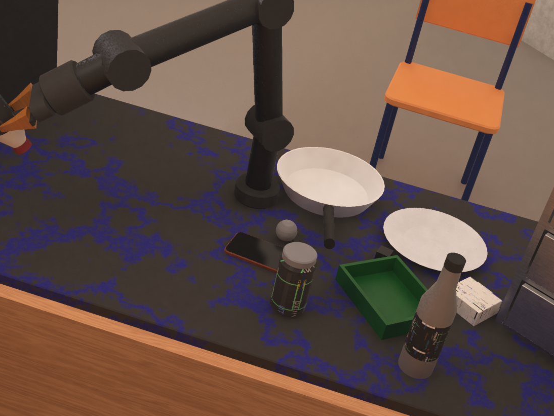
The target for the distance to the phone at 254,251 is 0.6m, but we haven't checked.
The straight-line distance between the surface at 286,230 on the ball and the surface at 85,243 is 0.4m.
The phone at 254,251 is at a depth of 1.5m.
